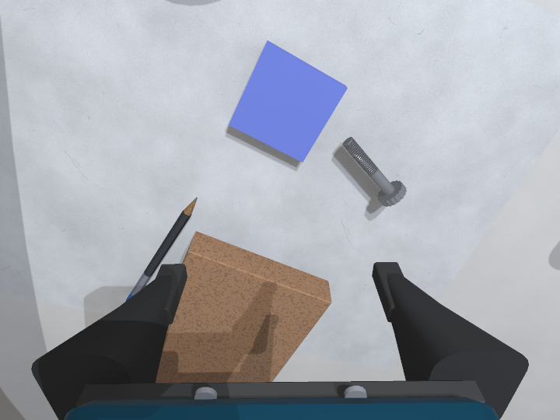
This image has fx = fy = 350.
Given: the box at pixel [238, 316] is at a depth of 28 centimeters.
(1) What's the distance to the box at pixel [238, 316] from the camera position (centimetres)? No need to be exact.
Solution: 28 centimeters
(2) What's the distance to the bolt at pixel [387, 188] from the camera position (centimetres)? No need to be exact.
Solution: 24 centimeters
